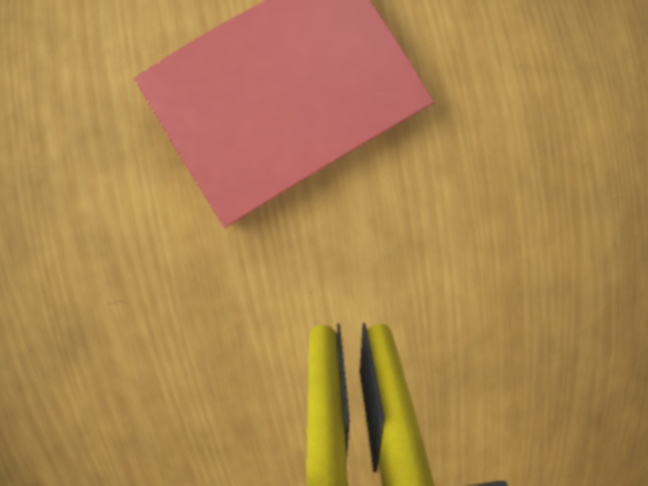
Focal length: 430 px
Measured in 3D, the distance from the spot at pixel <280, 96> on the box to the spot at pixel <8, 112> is 182 mm.
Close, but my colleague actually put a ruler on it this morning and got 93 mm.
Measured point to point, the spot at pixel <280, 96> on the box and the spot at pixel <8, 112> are 93 mm apart.
